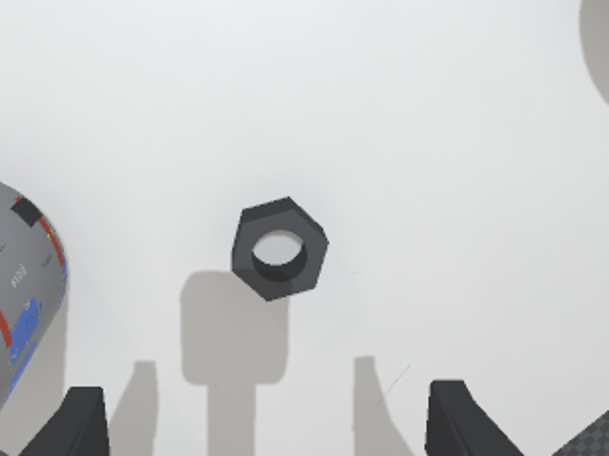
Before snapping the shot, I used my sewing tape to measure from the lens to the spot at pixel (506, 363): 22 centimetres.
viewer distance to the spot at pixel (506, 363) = 22 centimetres
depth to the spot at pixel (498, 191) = 19.9 centimetres
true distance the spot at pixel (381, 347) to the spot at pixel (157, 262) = 7.9 centimetres
